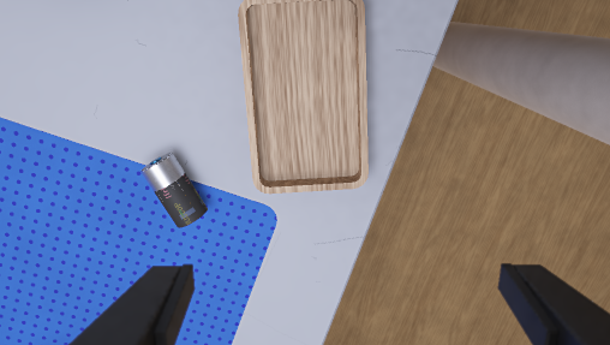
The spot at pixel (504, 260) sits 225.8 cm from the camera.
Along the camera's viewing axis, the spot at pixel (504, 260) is 225.8 cm out.
